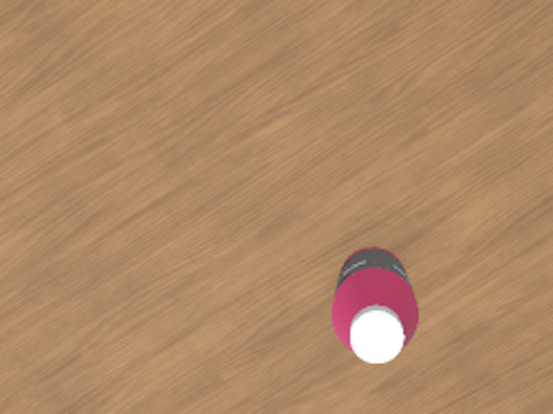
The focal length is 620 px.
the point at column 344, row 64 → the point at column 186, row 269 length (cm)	21
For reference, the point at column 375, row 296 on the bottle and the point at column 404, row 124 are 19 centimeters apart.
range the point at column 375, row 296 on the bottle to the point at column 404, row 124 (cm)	19
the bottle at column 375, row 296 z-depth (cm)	39
